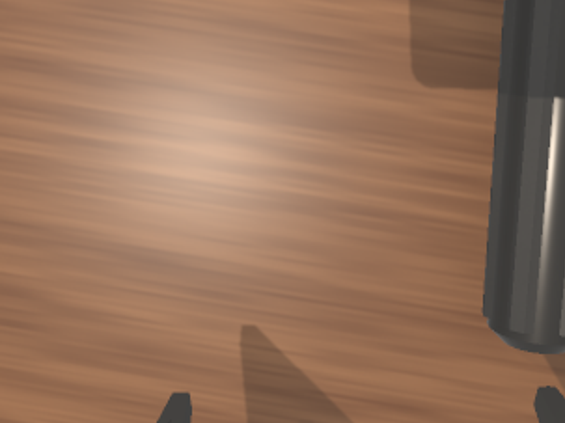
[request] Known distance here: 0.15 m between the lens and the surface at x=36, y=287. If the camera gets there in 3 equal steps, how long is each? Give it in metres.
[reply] 0.05 m.
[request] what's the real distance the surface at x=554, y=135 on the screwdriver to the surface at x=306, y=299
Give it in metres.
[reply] 0.06 m.
